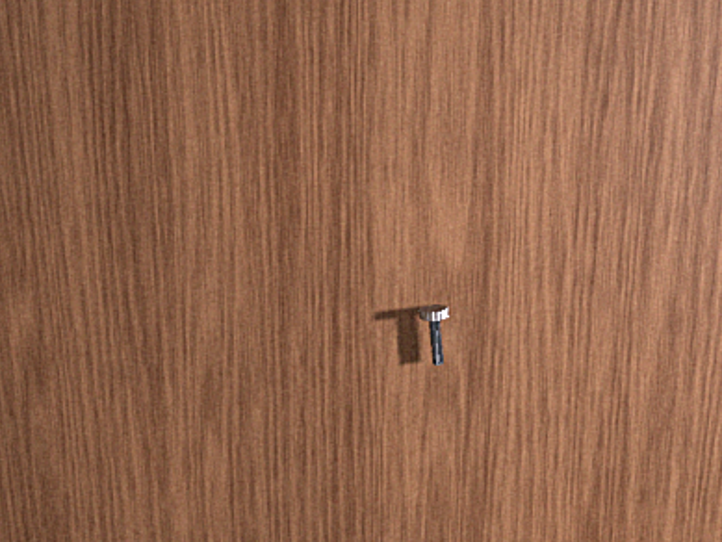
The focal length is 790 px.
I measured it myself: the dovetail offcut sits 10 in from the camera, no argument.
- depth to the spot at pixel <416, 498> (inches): 11.1
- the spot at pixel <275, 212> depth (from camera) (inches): 10.2
